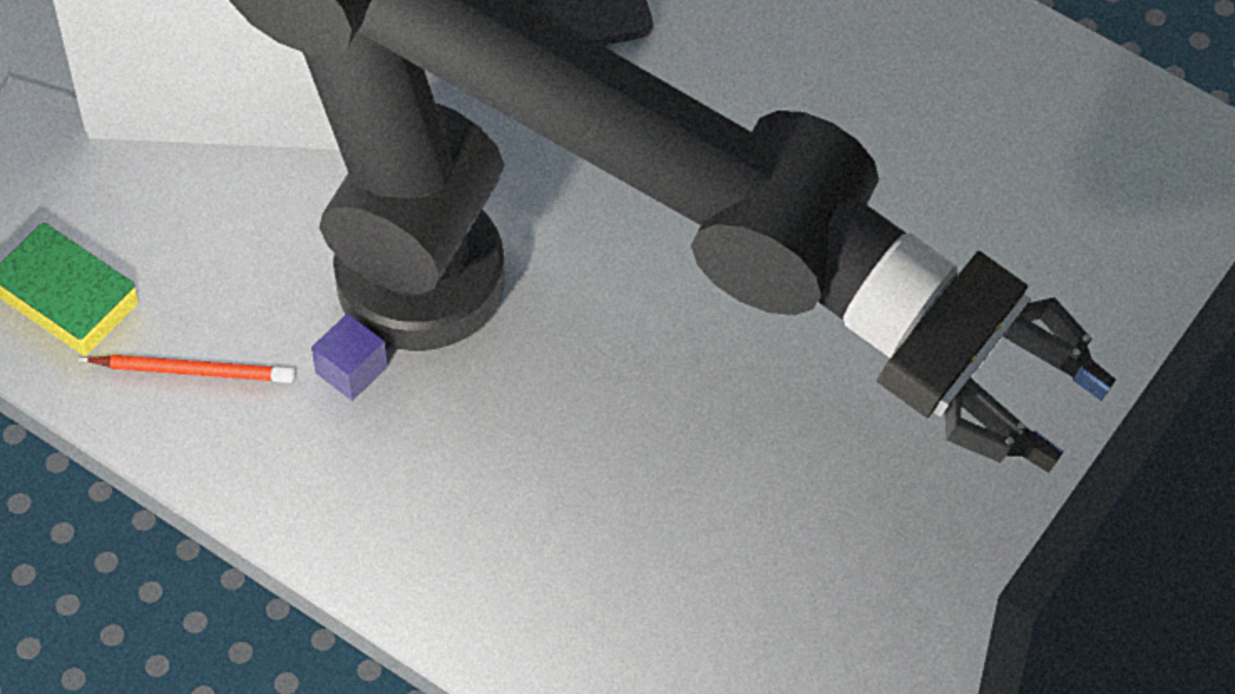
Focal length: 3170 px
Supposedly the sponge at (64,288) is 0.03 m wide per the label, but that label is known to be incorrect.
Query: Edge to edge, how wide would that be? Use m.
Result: 0.06
